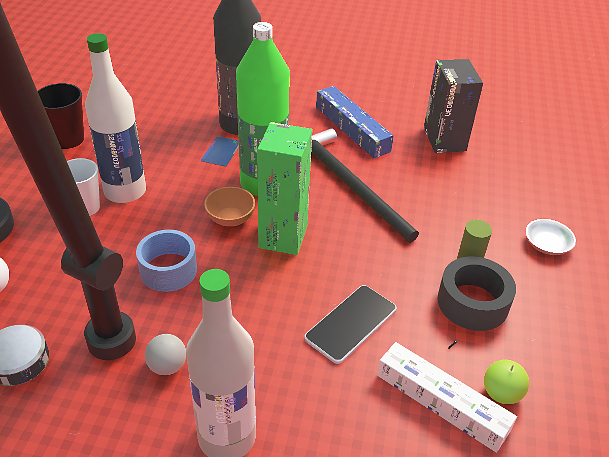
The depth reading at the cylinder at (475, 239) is 1089 millimetres.
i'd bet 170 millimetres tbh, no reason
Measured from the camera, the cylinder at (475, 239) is 1089 millimetres away.
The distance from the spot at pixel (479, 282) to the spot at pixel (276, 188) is 360 millimetres.
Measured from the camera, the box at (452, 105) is 1293 millimetres away.
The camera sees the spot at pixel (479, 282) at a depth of 1103 millimetres.
